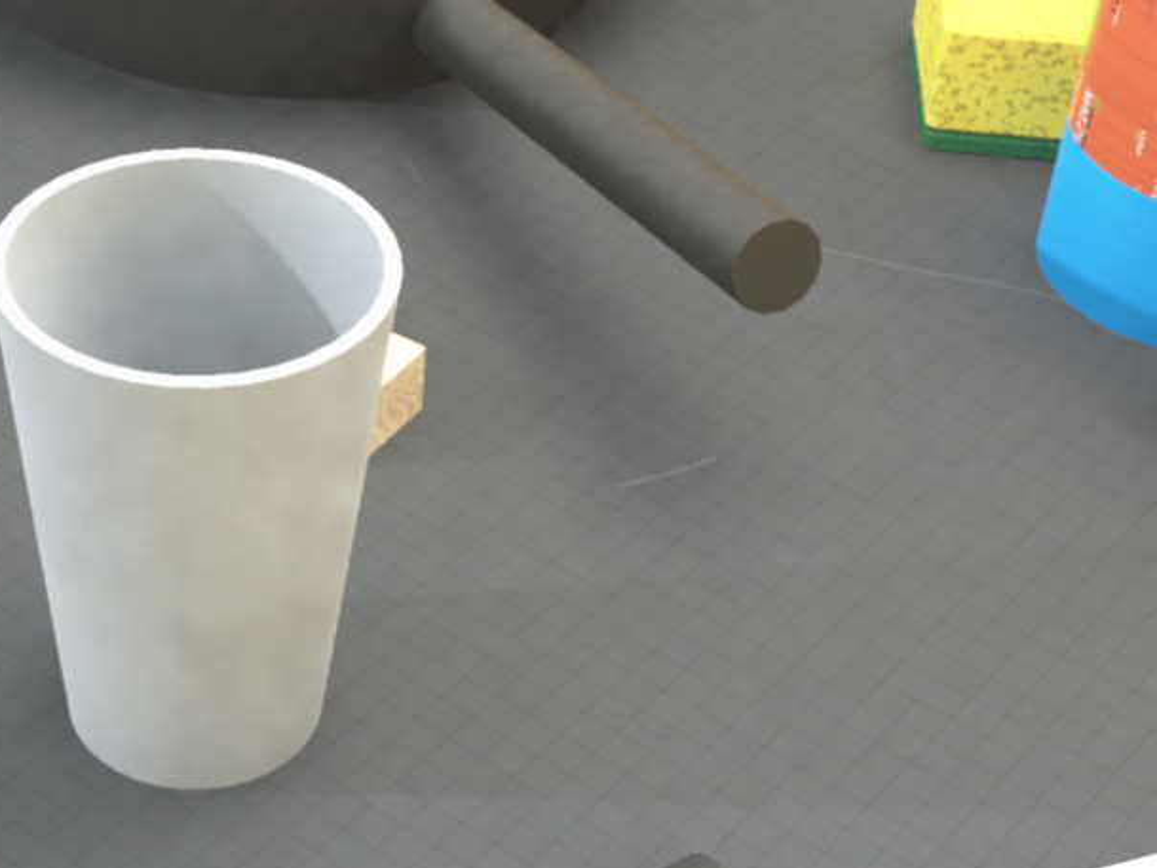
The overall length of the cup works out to 4.9 inches.
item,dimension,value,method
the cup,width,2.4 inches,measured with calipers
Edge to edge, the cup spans 2.4 inches.
